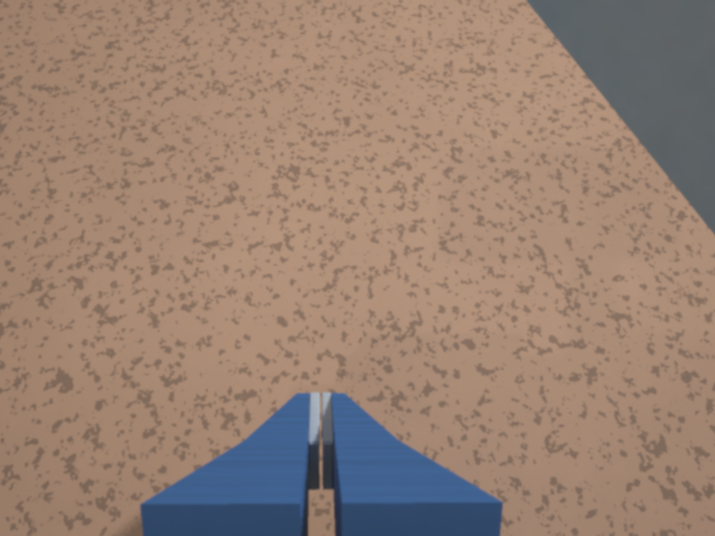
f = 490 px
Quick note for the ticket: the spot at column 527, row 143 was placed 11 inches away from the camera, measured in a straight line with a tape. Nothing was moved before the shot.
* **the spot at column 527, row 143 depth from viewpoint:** 11 inches
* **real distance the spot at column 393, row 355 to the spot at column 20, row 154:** 9 inches
